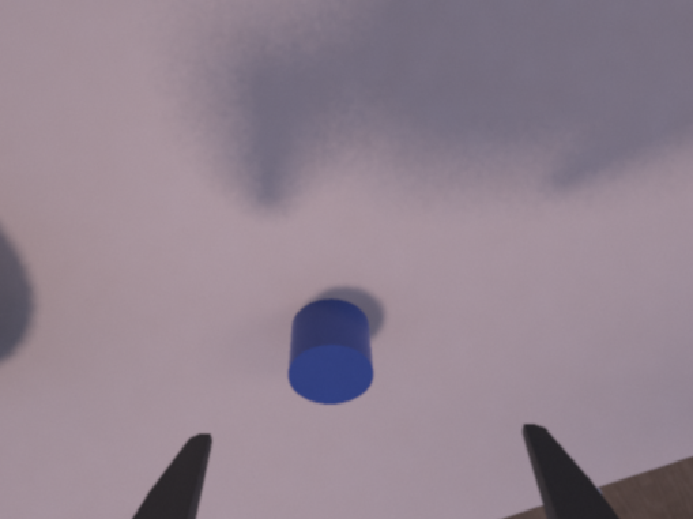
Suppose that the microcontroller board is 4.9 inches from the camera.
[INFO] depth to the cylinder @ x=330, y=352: 8.1 inches
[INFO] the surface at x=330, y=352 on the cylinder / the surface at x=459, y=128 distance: 3.7 inches
